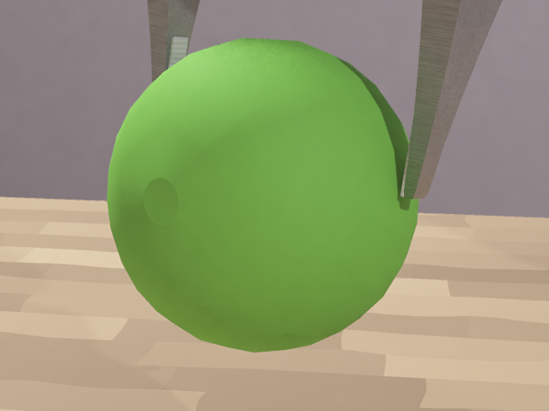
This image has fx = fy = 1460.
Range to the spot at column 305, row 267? 0.328 m.
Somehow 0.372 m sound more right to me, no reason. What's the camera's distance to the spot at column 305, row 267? It's roughly 0.328 m from the lens.
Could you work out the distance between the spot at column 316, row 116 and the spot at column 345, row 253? Straight line: 0.032 m.
